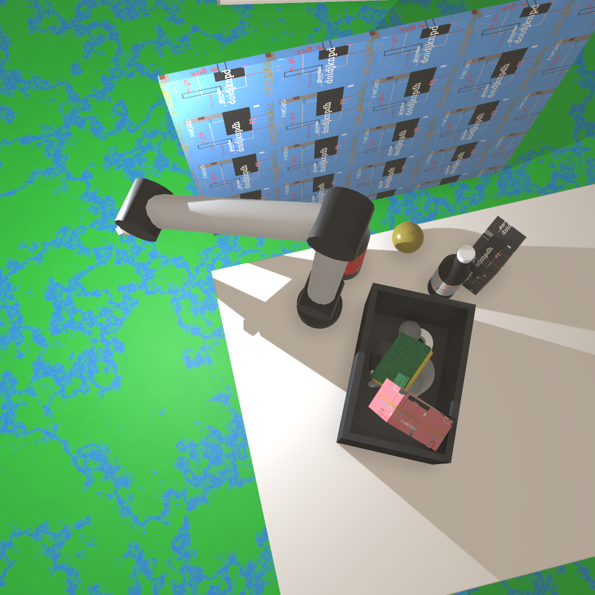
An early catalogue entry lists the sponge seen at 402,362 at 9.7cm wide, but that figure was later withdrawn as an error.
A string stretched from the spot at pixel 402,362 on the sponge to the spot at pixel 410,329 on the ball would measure 12.1cm.
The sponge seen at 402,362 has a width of 7.3cm.
